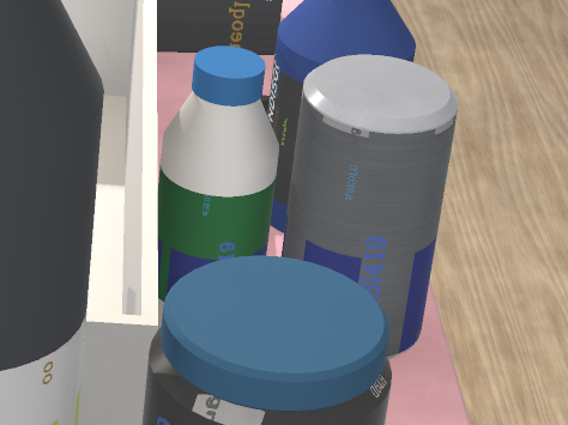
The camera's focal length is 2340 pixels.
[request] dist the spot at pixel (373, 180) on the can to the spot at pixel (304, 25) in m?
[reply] 0.126
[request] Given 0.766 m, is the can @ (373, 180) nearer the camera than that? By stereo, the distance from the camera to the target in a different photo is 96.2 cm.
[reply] No
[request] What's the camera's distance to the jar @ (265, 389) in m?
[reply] 0.736
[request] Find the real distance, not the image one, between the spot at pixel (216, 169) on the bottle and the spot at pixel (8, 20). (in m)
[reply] 0.309
